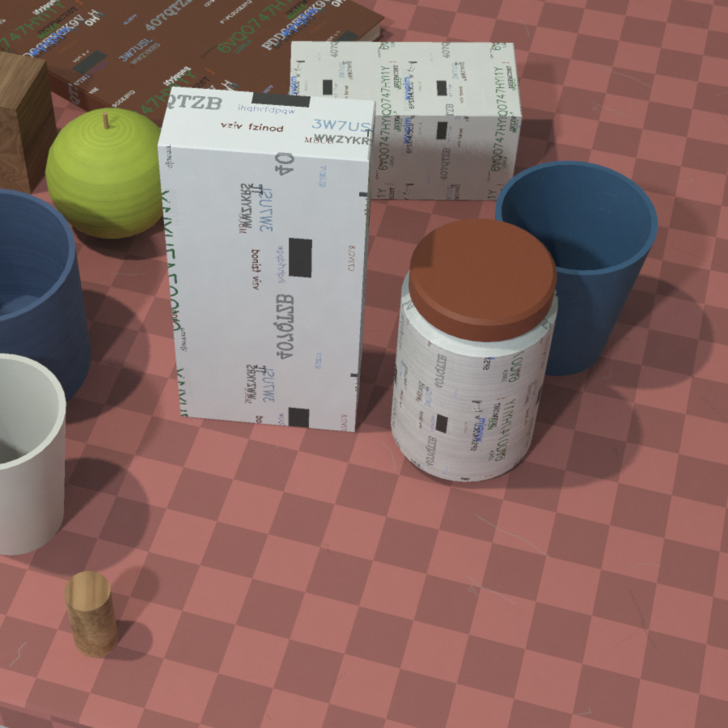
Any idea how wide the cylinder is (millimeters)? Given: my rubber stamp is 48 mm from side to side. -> 19 mm.
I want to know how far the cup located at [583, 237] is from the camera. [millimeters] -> 807 mm.
